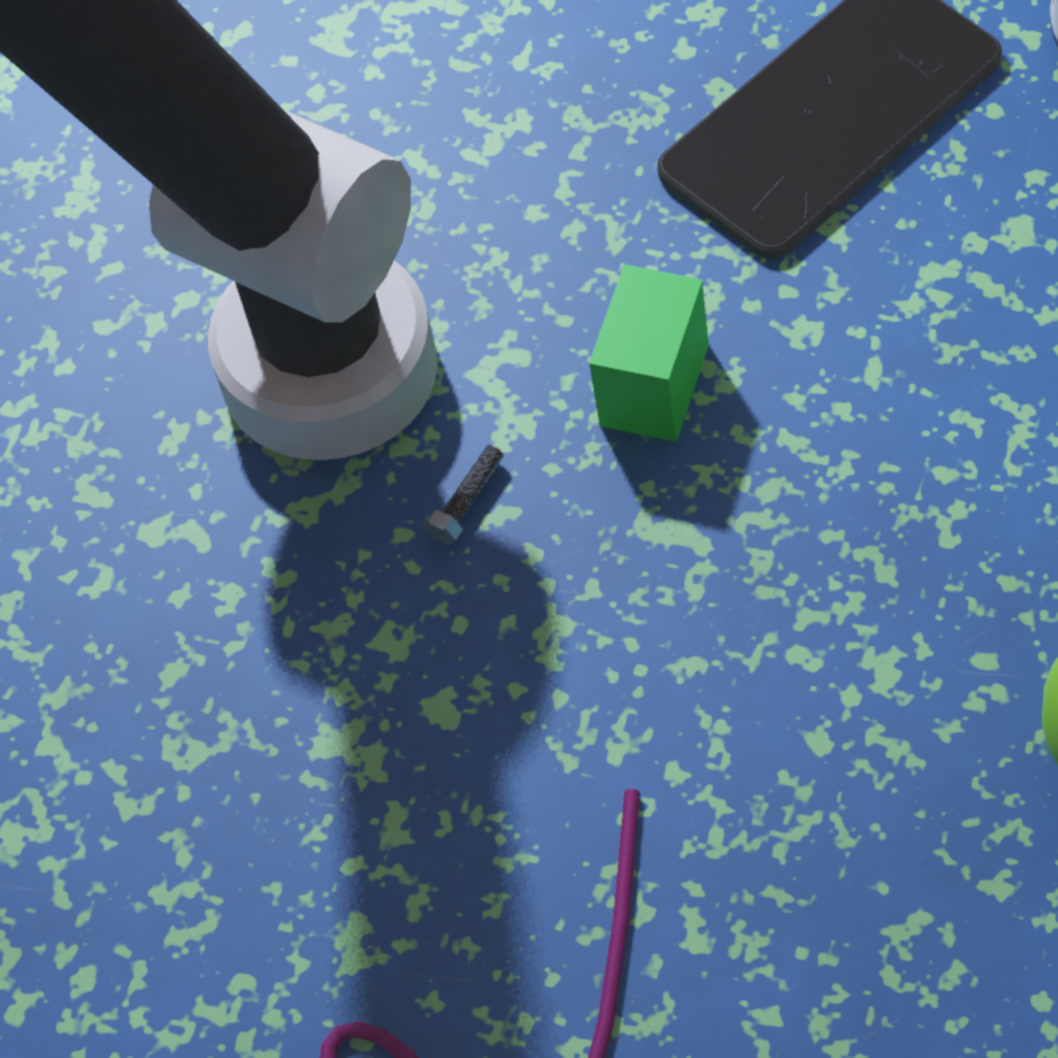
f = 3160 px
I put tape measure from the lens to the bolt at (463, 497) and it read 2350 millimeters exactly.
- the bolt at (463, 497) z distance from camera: 2350 millimeters
